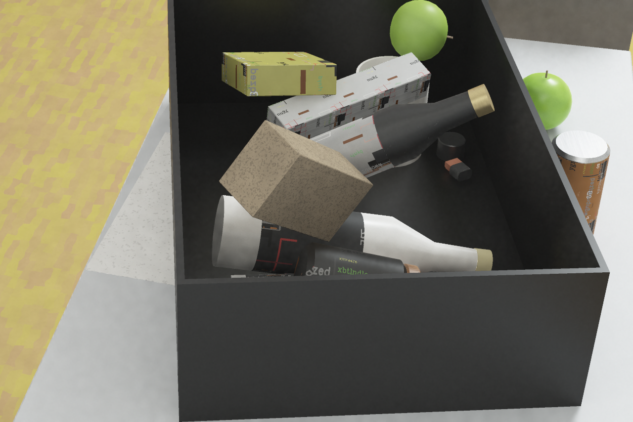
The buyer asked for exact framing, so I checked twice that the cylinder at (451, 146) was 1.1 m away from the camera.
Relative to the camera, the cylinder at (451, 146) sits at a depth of 1.1 m.
